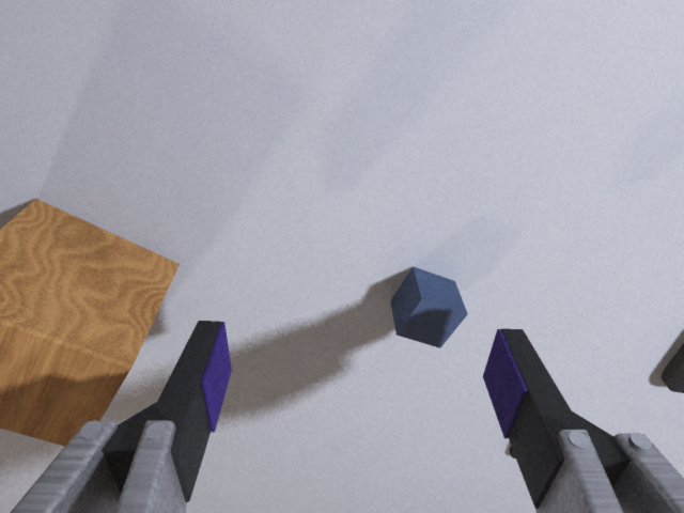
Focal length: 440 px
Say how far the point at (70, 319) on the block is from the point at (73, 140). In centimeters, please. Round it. 6 cm
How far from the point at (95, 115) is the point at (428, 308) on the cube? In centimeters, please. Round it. 13 cm
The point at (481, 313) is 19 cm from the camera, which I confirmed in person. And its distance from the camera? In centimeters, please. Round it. 19 cm
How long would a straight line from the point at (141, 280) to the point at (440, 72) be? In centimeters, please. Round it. 12 cm
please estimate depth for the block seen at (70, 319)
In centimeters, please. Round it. 13 cm
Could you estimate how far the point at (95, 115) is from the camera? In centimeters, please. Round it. 14 cm
